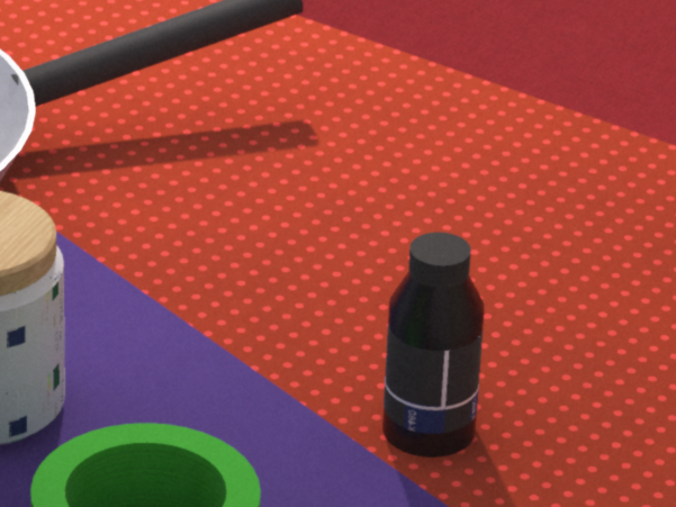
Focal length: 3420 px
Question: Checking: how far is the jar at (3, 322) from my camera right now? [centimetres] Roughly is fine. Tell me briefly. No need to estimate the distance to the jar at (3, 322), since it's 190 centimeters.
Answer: The jar at (3, 322) has a depth from the camera of 190 centimeters.

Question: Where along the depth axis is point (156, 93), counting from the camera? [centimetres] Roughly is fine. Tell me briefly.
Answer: Point (156, 93) sits 229 centimeters from the camera.

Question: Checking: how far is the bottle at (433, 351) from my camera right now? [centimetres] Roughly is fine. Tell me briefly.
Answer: The depth of the bottle at (433, 351) is 192 centimeters.

